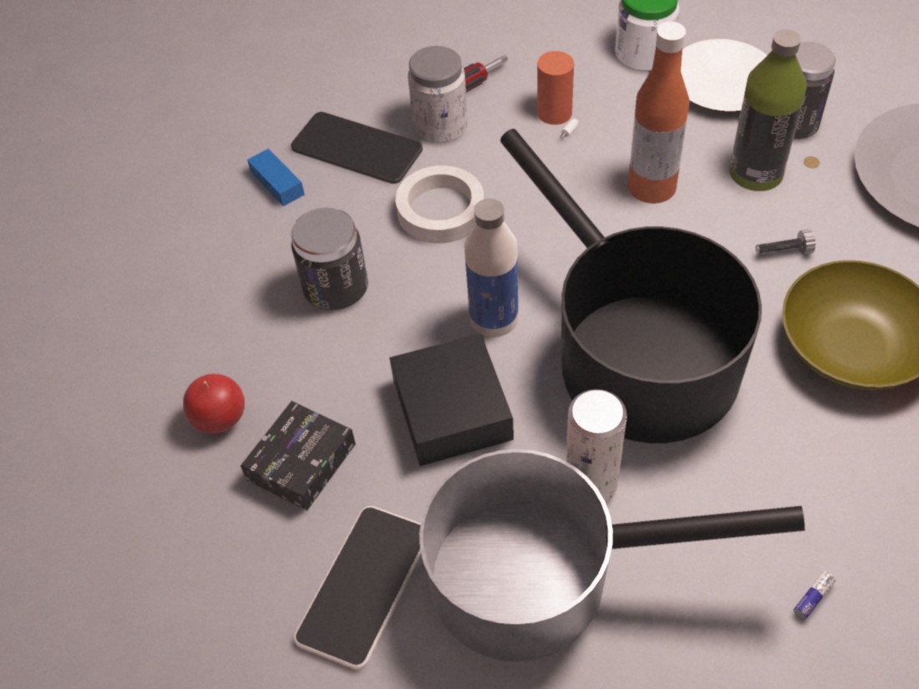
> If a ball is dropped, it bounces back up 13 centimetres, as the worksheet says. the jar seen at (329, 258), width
7.1 centimetres
